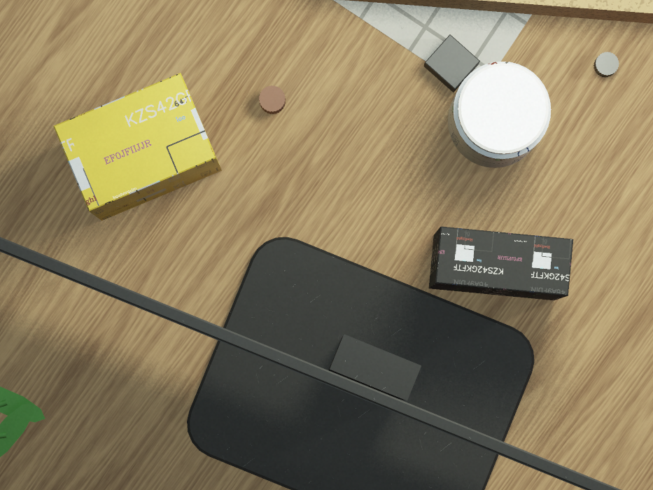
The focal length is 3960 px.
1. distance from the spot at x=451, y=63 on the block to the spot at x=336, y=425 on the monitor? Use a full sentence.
In the real scene, the spot at x=451, y=63 on the block and the spot at x=336, y=425 on the monitor are separated by 0.3 metres, point to point.
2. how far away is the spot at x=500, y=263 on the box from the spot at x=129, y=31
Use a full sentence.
In the real scene, the spot at x=500, y=263 on the box and the spot at x=129, y=31 are separated by 0.4 metres, point to point.
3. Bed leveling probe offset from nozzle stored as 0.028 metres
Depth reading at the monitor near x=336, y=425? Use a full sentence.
The monitor near x=336, y=425 has a depth from the camera of 2.9 metres.
